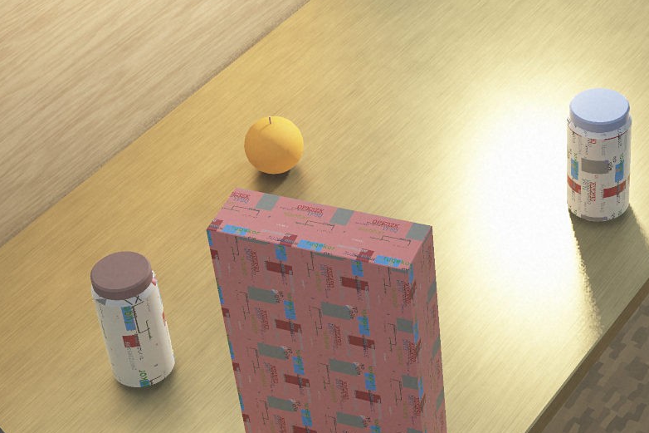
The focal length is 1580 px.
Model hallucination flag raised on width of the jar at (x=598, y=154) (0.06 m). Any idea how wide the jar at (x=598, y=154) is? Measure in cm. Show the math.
Depth ≈ 178.1 cm
Edge pixels: (567, 154), (630, 154)
Apparent size = 630 - 567 = 63 px
True size = depth · apparent size / focal length = 178.1 · 63 / 1580 = 7.1 cm
